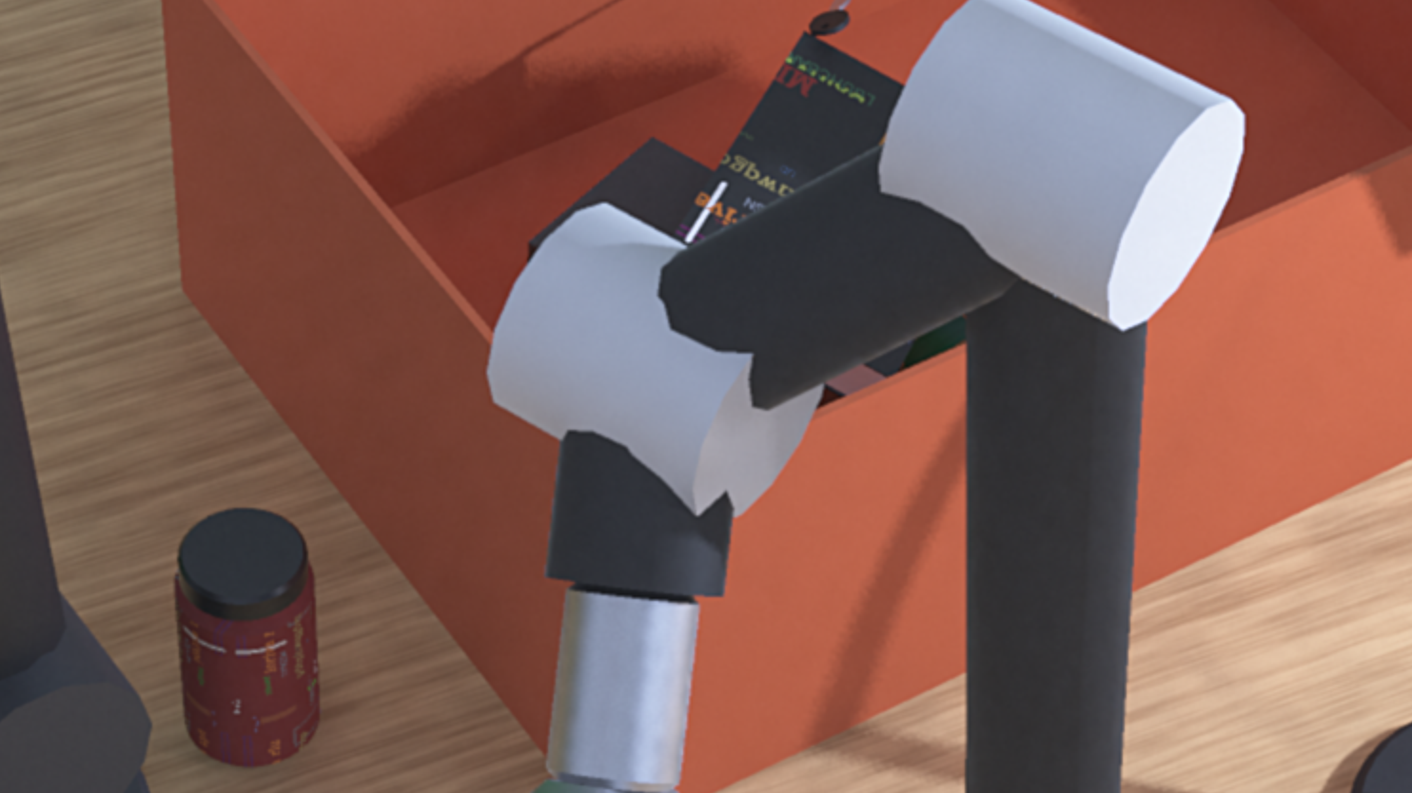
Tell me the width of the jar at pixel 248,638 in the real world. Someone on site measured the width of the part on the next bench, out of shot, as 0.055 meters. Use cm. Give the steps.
Distance from the camera ≈ 184.1 cm
Edge pixels: (178, 640), (316, 634)
Size in pixels = √((316 - 178)² + (640 - 634)²) = 138 px
Focal length ≈ 4260 px
Real size = distance from the camera · size in pixels / focal length = 184.1 · 138 / 4260 = 6.0 cm
